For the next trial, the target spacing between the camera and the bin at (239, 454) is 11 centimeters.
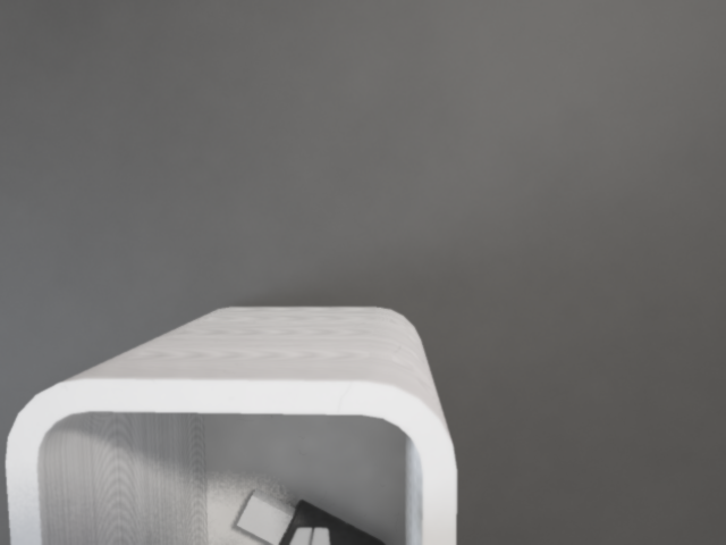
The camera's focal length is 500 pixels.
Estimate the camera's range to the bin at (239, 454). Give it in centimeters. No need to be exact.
18 centimeters
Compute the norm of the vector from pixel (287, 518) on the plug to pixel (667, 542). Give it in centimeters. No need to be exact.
14 centimeters
